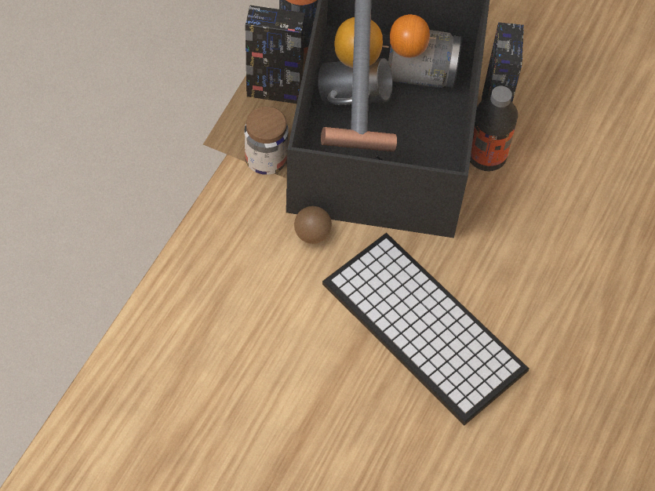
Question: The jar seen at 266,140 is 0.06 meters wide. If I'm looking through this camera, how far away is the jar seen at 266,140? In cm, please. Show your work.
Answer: Physical span ≈ 6.0 cm (your figure)
Endpoints: (245, 140), (287, 140)
Span in the image = 287 − 245 = 42 px
Focal length ≈ 1380 px
Distance = focal length × physical span / span in the image = 1380 × 6.0 / 42 = 197.1 cm
